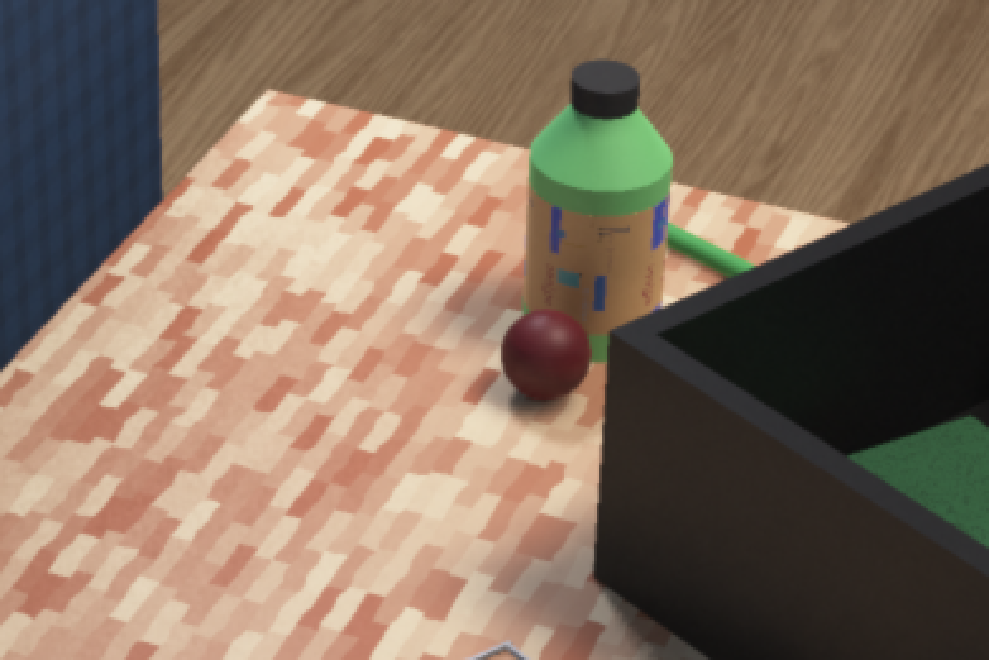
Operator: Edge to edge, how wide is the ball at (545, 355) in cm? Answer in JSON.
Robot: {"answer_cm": 4}
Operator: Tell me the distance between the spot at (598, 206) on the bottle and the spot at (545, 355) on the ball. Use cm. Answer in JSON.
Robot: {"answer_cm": 7}
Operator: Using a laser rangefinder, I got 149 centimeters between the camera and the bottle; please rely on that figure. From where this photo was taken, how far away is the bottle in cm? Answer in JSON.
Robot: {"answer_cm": 149}
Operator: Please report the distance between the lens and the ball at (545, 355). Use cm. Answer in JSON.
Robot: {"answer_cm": 148}
